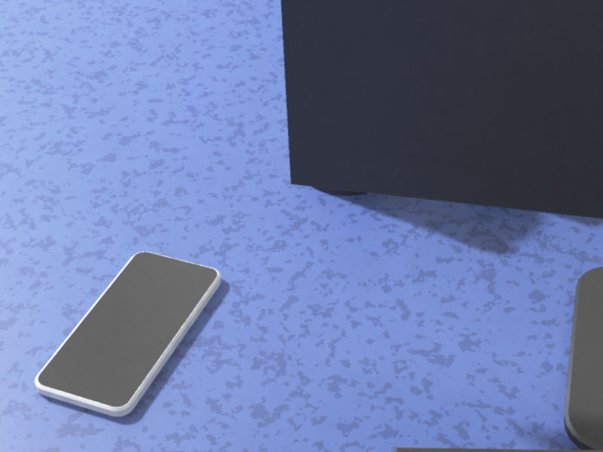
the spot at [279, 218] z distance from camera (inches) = 36.1
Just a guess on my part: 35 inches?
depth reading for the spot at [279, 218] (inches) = 36.1
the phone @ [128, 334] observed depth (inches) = 32.1
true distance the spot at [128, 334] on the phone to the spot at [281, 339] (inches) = 4
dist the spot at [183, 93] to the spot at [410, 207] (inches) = 9.9
